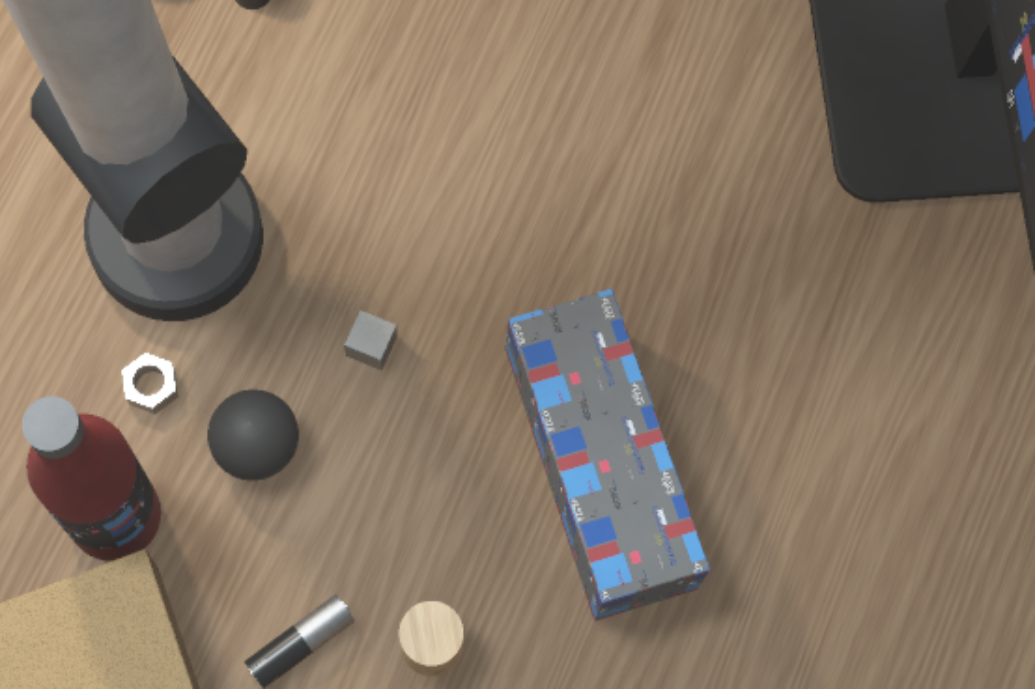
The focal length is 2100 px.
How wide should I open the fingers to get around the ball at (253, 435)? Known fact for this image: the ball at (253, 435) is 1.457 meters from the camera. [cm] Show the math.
Distance from the camera ≈ 145.7 cm (your figure)
Edges: (220, 467), (285, 402)
Size in the image = √((285 − 220)² + (467 − 402)²) = 92 px
Real size = distance from the camera × size in the image / focal length = 145.7 × 92 / 2100 = 6.4 cm
